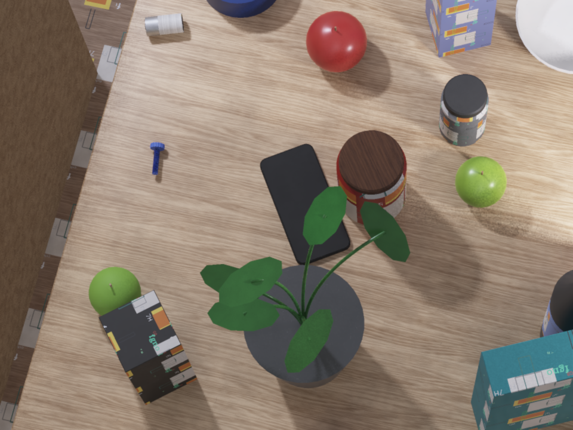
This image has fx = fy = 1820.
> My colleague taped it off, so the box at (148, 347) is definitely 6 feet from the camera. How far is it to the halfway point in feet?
3 feet
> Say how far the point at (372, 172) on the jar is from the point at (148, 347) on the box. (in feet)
around 1 foot
